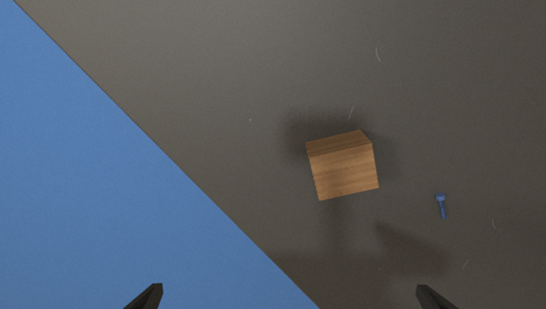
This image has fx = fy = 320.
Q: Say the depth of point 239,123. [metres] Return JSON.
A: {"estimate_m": 0.264}
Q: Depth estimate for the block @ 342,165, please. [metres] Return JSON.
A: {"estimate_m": 0.236}
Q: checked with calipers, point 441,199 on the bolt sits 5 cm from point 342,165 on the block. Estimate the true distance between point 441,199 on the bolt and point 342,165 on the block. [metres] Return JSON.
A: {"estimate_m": 0.05}
